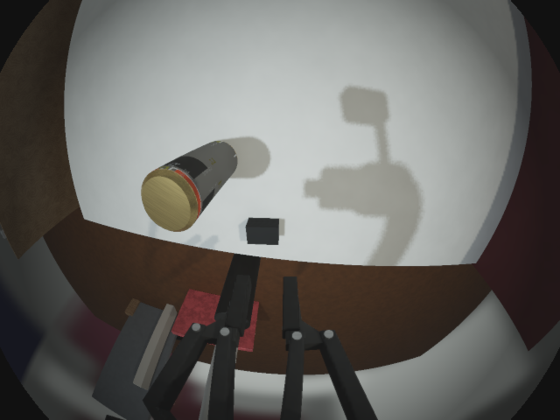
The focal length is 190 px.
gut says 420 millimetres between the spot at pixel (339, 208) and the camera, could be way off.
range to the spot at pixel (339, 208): 272 millimetres.
